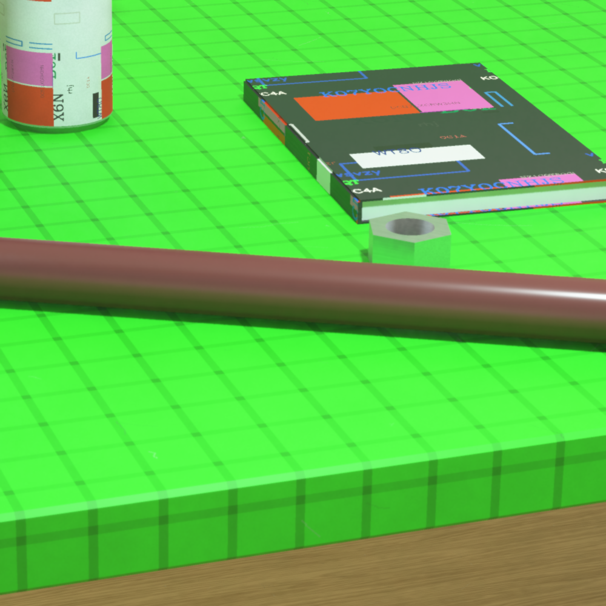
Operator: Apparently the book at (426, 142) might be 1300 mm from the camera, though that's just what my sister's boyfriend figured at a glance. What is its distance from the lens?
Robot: About 1137 mm
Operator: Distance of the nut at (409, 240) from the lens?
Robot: About 1001 mm
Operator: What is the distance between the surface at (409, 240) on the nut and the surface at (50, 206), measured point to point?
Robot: About 173 mm
